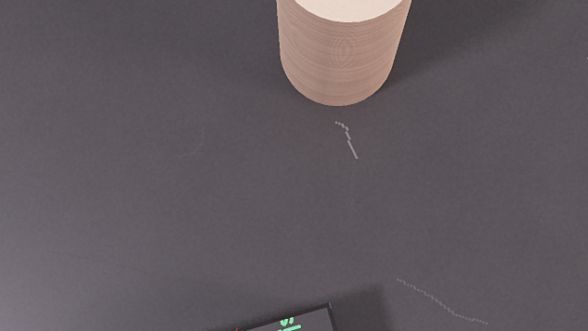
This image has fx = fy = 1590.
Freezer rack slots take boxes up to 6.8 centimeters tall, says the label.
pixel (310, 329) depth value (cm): 29.3
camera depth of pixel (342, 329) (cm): 32.2
